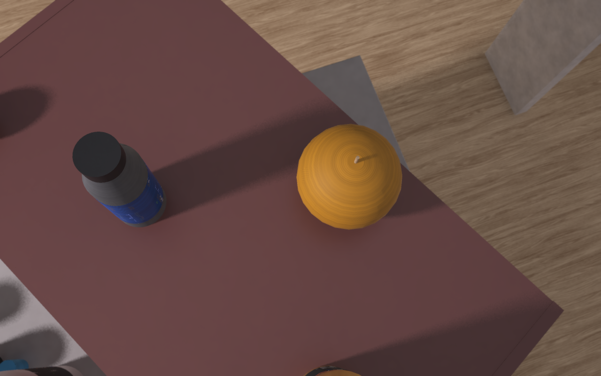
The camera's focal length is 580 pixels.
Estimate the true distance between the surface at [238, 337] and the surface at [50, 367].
~0.445 meters

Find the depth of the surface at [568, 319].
~1.534 meters

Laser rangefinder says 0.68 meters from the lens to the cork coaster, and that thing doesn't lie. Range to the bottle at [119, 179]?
~0.376 meters

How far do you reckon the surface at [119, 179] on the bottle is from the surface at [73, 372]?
~0.545 meters

